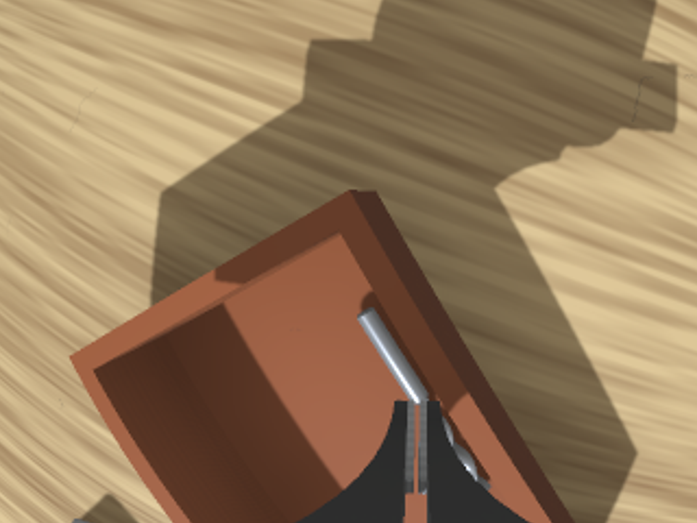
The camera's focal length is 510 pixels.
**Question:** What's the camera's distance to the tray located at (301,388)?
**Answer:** Seen from the camera, the tray located at (301,388) lies at a depth of 150 mm.

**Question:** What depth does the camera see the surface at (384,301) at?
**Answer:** The distance between the lens and the surface at (384,301) is 102 mm.

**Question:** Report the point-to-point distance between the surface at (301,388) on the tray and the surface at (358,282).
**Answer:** A string stretched from the surface at (301,388) on the tray to the surface at (358,282) would measure 38 mm.

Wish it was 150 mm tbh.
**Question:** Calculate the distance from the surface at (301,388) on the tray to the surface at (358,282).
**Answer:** As the crow flies, the surface at (301,388) on the tray to the surface at (358,282) is 38 mm.

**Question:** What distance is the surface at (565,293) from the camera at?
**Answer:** Relative to the camera, the surface at (565,293) sits at a depth of 135 mm.

